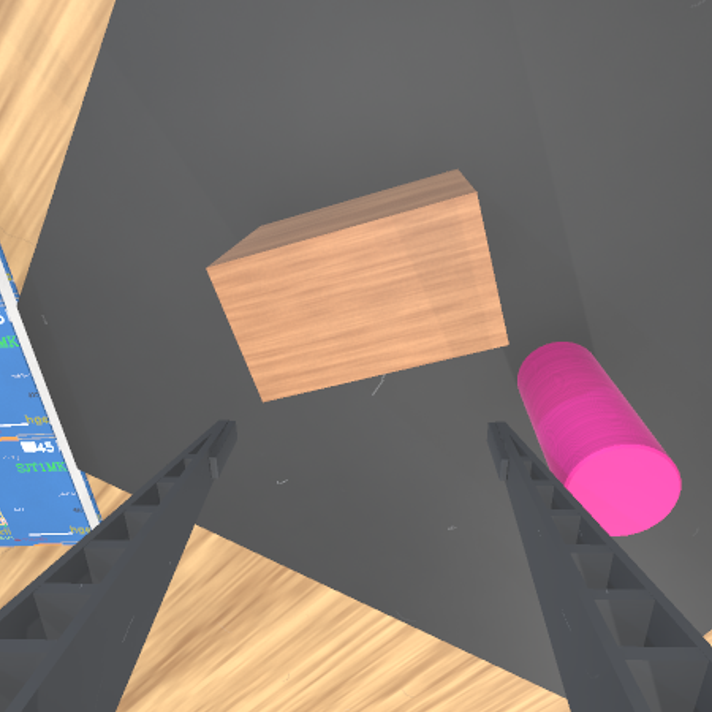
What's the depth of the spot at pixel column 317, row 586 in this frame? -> 28 cm.
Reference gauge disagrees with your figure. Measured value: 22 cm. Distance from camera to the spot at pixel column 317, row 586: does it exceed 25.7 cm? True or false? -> False.
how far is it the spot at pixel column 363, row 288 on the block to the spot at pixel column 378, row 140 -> 5.4 cm.
